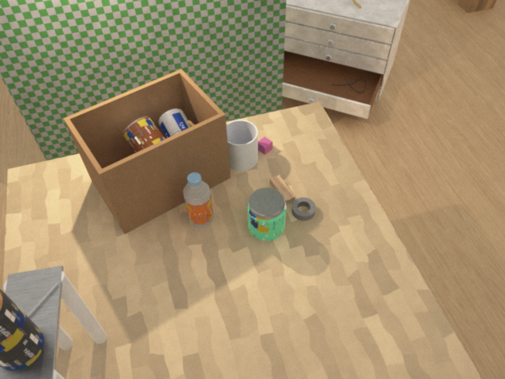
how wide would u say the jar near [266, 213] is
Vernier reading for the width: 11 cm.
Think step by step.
True span ~ 11.0 cm (as stated)
Answer: 11.0 cm
